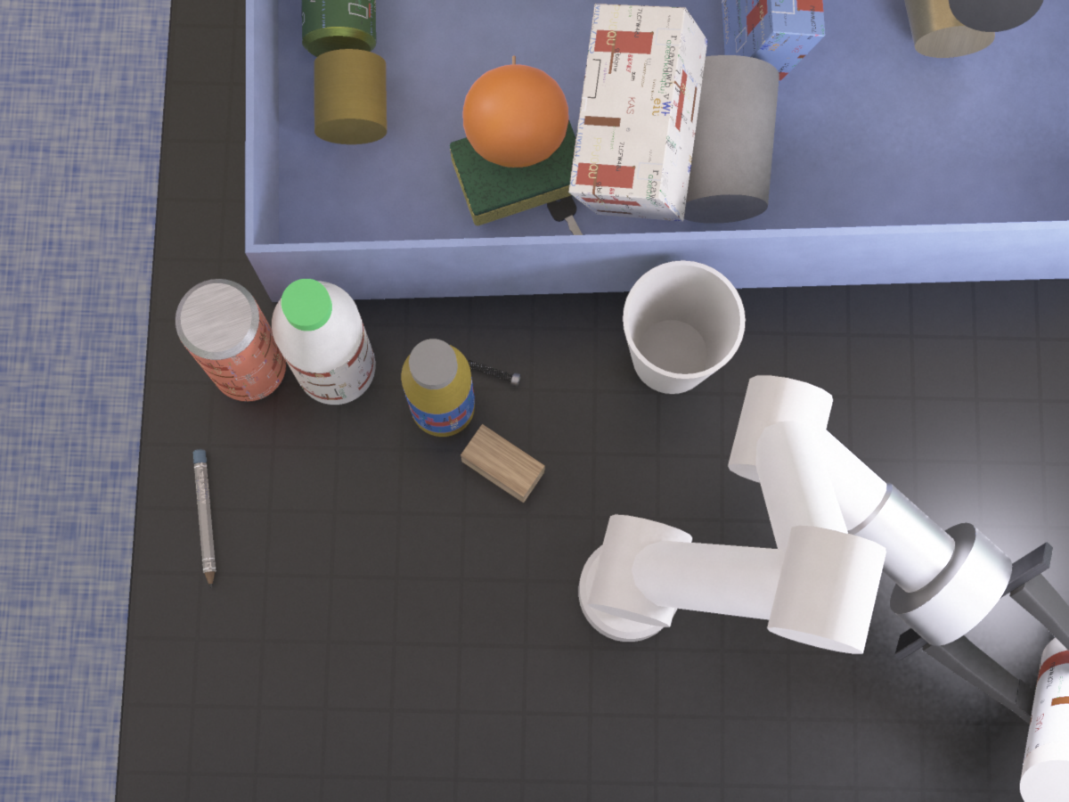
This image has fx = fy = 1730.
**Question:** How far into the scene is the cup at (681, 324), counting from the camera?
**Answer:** 1227 mm

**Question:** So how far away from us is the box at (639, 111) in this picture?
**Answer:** 1110 mm

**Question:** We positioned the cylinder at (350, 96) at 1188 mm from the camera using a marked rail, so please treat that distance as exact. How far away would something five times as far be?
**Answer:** 5940 mm

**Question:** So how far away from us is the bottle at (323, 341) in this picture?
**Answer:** 1066 mm

